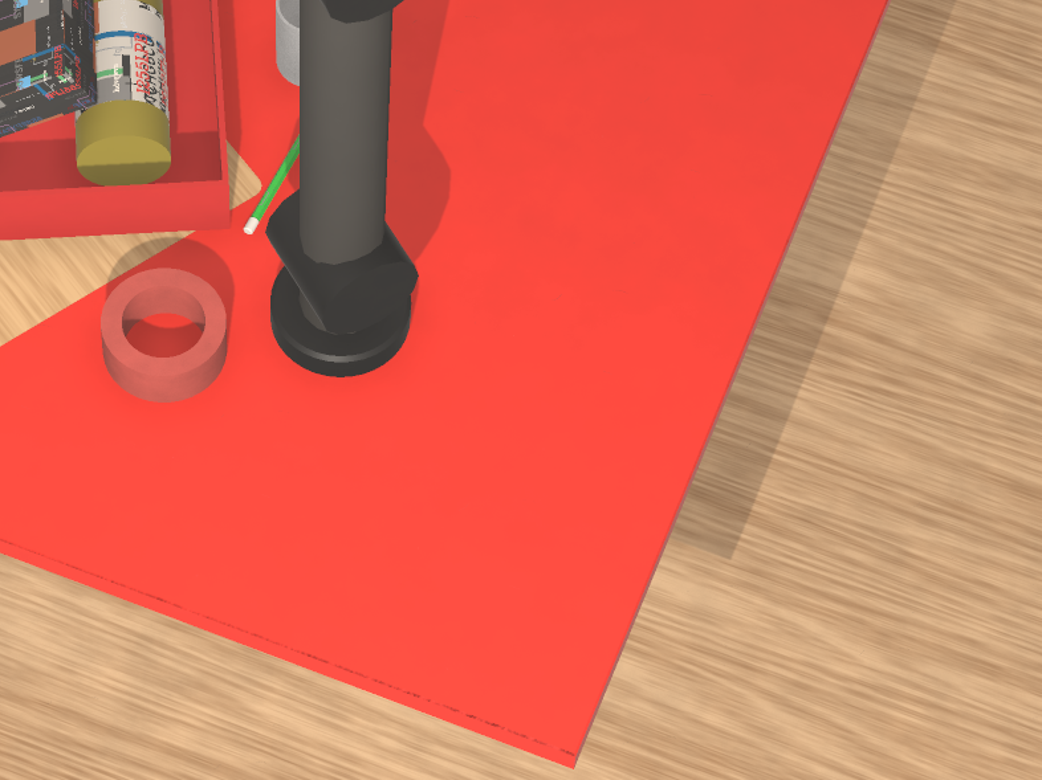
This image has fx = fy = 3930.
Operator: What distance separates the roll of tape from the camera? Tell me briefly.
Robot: Maybe 359 cm.
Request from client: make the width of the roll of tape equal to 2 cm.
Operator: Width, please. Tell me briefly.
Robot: Looks like 11 cm.
